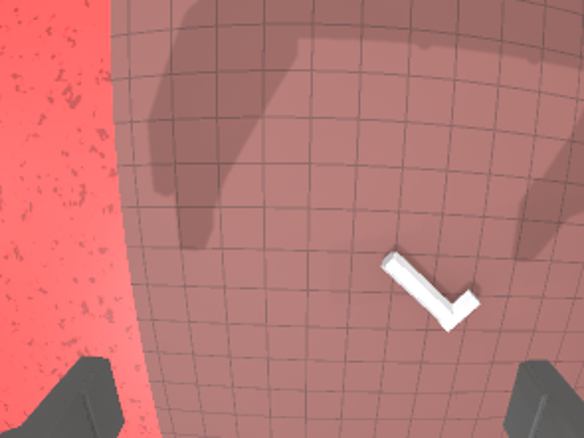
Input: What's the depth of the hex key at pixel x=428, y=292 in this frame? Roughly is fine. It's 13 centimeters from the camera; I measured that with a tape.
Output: 13 centimeters, going by the figure you gave.
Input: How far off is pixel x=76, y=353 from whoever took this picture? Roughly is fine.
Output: The camera is 15 centimeters from pixel x=76, y=353.
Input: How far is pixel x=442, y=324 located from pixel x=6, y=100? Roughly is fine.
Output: I get 16 centimeters.
